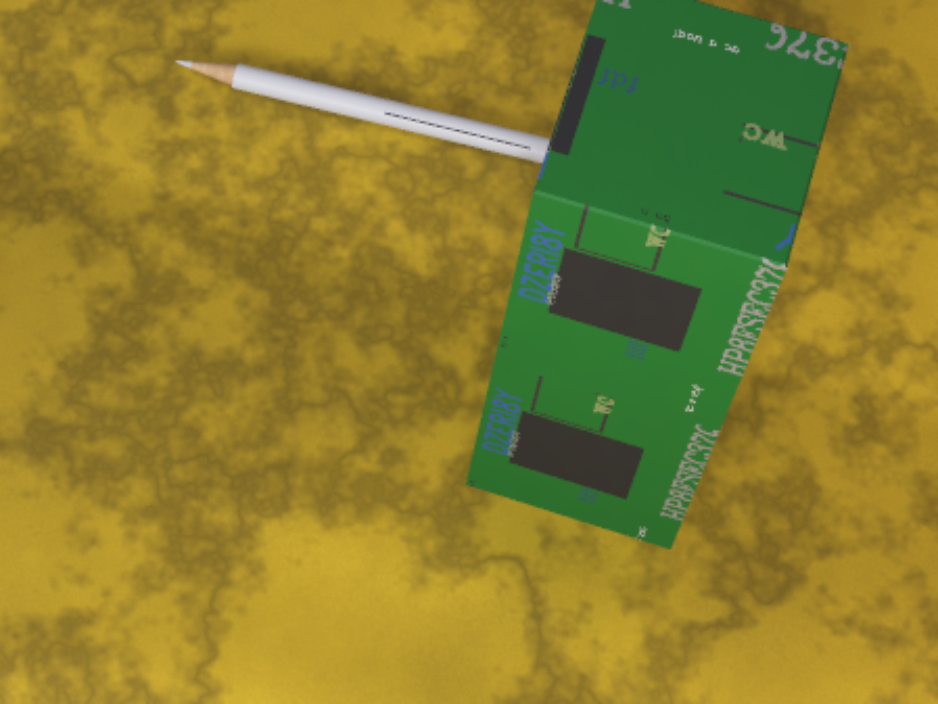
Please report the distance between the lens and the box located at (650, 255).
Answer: 75.4 centimetres
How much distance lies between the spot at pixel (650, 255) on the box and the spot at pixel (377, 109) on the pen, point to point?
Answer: 23 centimetres
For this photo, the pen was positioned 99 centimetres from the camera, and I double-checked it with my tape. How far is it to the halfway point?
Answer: 49.5 centimetres
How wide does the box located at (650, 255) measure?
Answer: 6.6 centimetres
